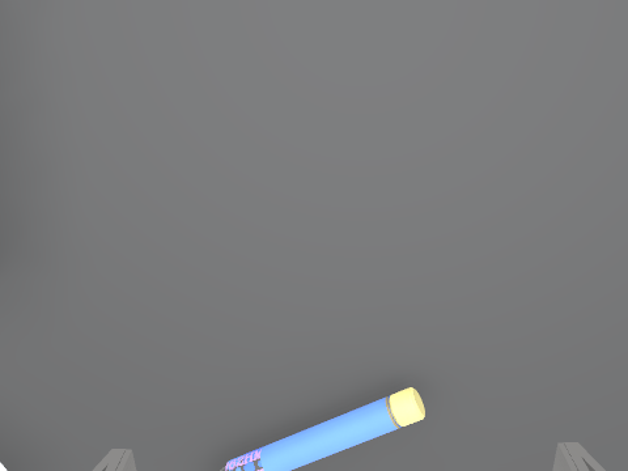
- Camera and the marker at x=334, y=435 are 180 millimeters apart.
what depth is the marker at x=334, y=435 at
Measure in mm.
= 180
